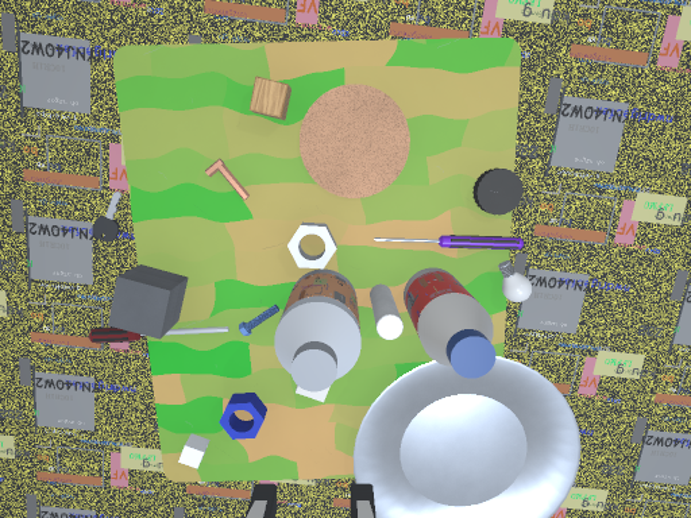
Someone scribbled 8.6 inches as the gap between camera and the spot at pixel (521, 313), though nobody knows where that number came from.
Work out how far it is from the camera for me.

17.2 inches

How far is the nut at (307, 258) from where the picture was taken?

16 inches

